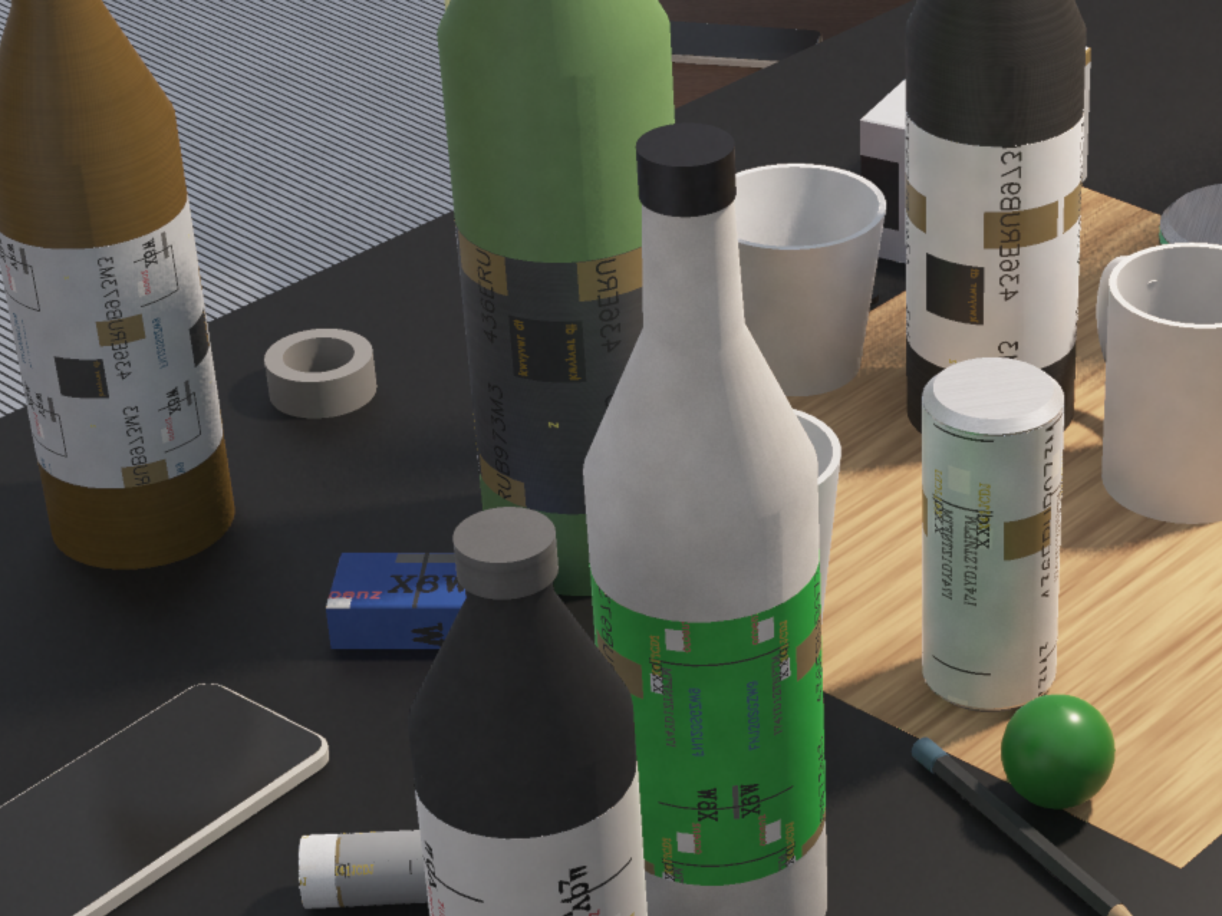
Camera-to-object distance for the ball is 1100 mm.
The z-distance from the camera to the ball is 1100 mm.
